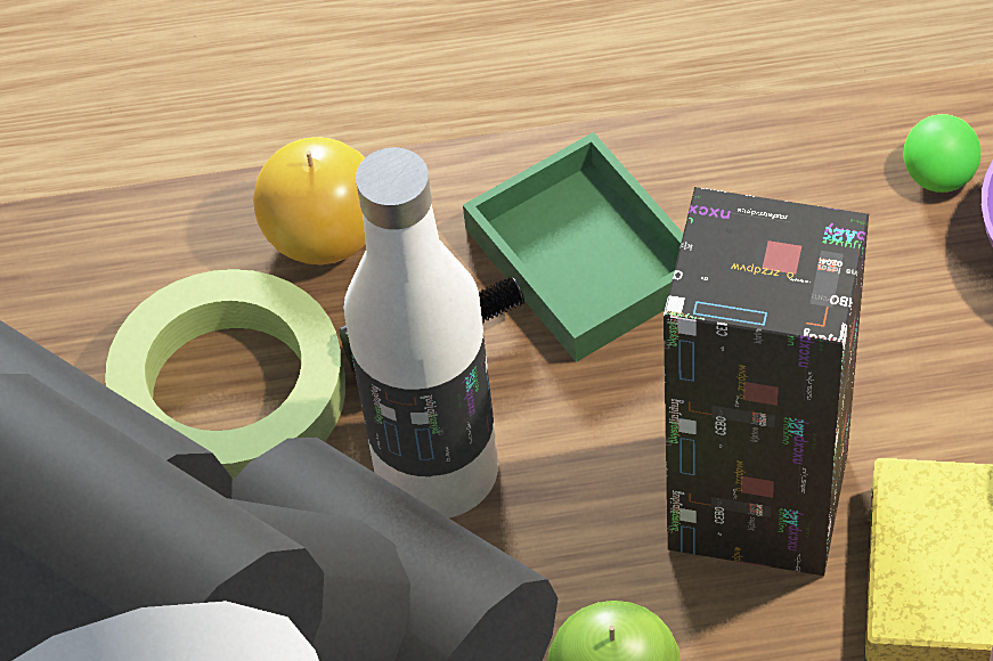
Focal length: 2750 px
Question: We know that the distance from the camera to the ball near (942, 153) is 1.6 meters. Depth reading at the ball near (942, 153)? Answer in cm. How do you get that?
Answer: Depth: about 160.0 cm (given)
There's nothing to calculate: the depth is 160.0 cm.
